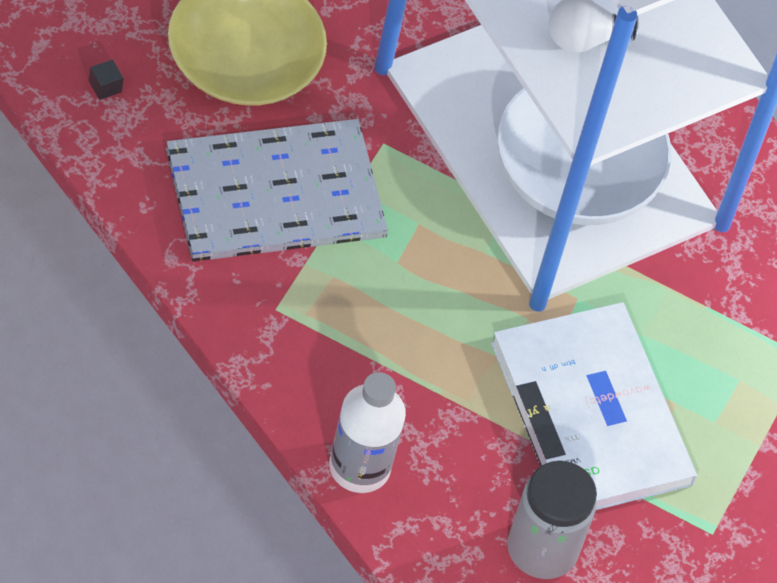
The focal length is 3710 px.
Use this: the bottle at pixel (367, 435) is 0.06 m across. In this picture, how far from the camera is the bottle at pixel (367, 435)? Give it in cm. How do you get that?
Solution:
Physical size ≈ 6.0 cm (as stated)
Edge pixels: (338, 424), (398, 439)
Size in the image = sqrt((398 - 338)^2 + (439 - 424)^2) = 62 px
Depth = focal length * physical size / size in the image = 3710 * 6.0 / 62 = 359.0 cm
